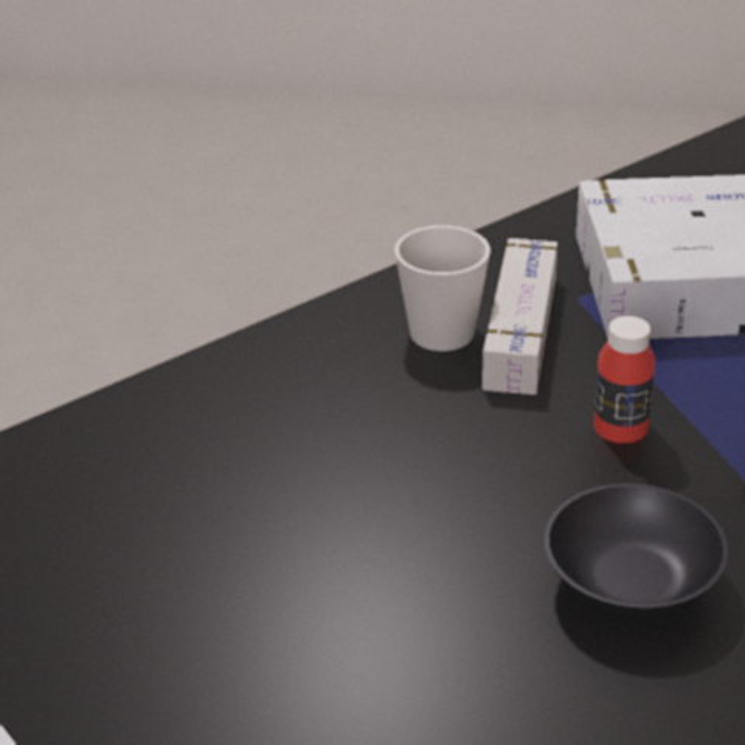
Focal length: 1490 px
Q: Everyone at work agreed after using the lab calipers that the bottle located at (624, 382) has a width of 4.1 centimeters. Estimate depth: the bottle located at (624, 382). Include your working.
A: Real size ≈ 4.1 cm (your figure)
Edge pixels: (598, 377), (653, 381)
Apparent size = √((653 − 598)² + (381 − 377)²) = 55 px
Depth = focal length × real size ÷ apparent size = 1490 × 4.1 ÷ 55 = 111.1 cm
